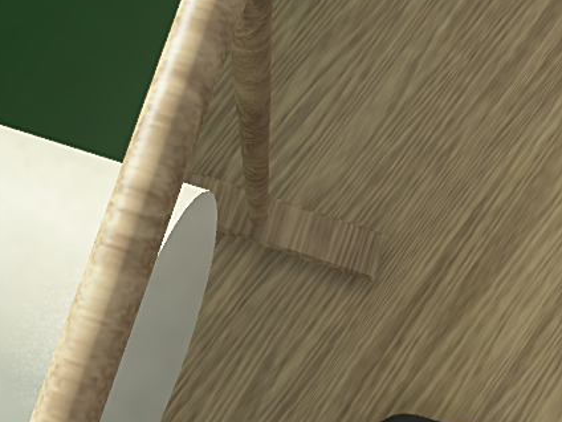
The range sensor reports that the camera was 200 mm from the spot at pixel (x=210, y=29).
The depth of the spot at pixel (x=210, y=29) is 200 mm.
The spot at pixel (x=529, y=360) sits 682 mm from the camera.
